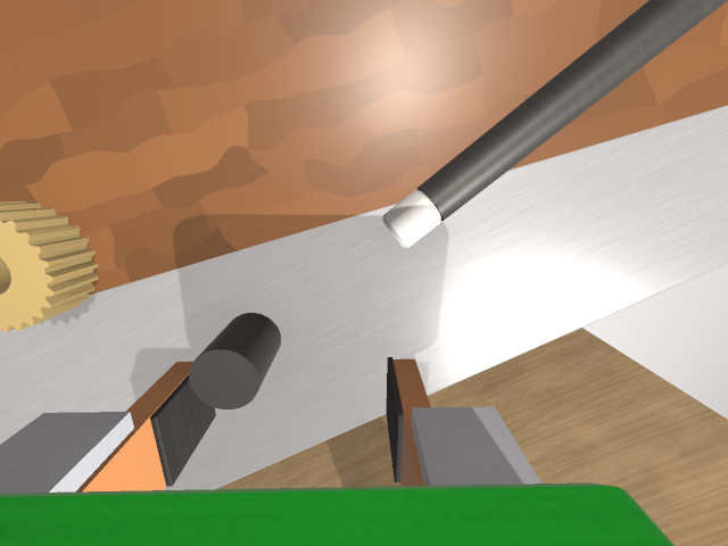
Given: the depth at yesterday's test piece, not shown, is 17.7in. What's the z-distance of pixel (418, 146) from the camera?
3in
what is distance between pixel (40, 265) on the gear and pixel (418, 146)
3.7in
